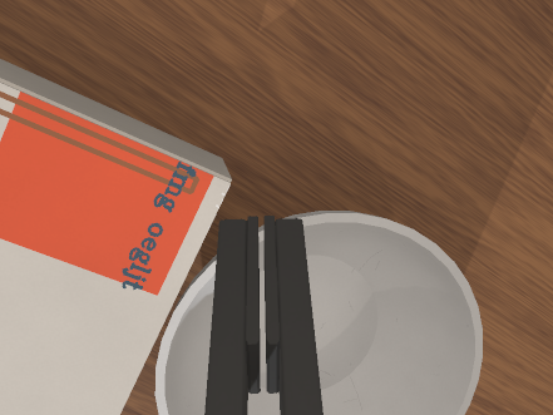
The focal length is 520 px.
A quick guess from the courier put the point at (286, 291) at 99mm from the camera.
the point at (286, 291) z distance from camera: 86mm
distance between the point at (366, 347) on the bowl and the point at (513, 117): 108mm
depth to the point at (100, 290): 154mm
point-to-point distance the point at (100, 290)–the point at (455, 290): 117mm
